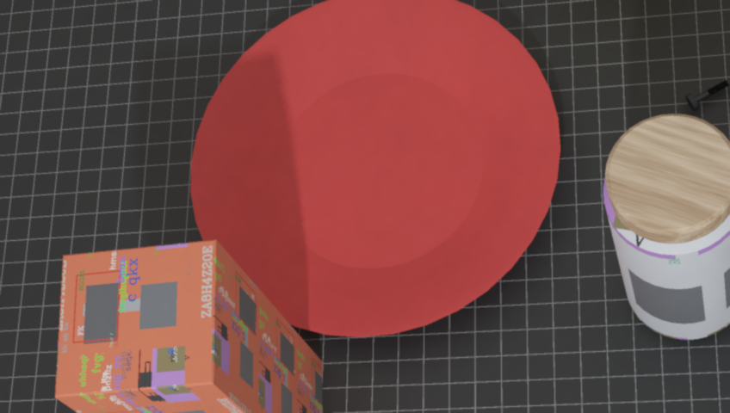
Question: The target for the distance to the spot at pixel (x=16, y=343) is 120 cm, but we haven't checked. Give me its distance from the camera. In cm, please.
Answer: ~92.4 cm

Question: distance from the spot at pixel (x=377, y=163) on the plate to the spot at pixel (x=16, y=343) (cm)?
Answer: ~23 cm

